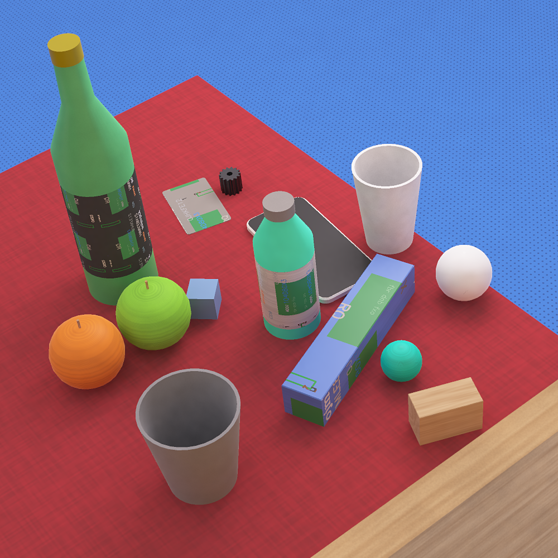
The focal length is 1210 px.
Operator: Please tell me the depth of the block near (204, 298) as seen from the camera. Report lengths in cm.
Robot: 122.8
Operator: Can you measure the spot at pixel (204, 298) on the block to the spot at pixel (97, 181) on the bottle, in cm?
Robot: 16.5
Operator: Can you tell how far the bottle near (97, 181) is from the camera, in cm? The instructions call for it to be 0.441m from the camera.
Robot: 116
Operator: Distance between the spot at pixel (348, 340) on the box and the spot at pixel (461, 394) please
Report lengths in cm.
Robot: 12.5
